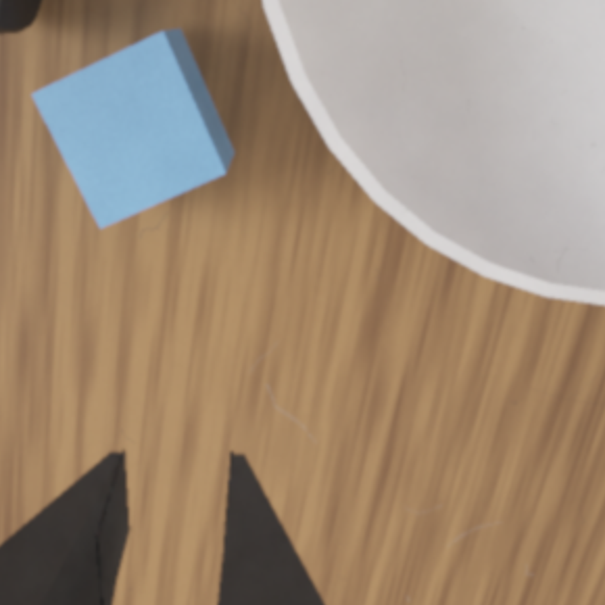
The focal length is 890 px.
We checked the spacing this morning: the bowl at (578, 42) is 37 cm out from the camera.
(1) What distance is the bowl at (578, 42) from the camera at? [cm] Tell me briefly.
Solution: The camera is 37 cm from the bowl at (578, 42).
